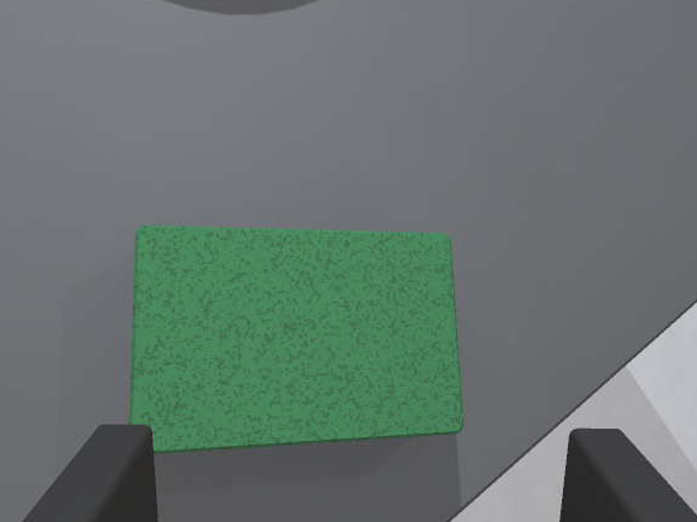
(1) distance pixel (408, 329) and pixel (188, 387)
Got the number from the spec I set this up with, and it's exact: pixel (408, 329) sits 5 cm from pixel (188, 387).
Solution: Based on your figure, 5 cm.
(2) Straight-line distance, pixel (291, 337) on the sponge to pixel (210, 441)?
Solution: 2.7 cm
